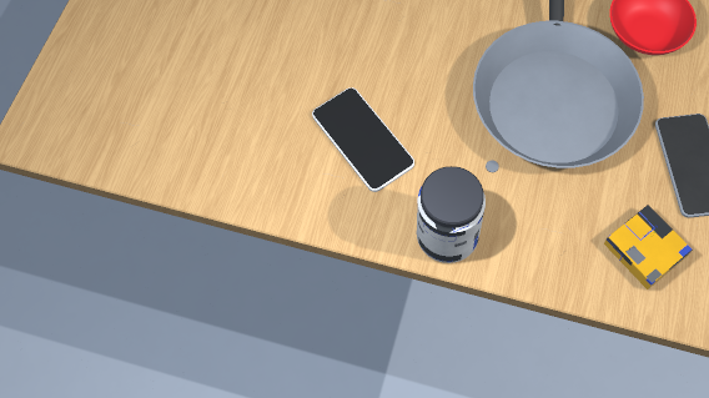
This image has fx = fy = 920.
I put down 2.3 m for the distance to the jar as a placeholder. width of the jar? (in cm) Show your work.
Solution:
Depth: about 112.7 cm
Endpoints: (417, 214), (482, 214)
Size in the image = 482 - 417 = 65 px
Real size = depth * size in the image / focal length = 112.7 * 65 / 920 = 8.0 cm
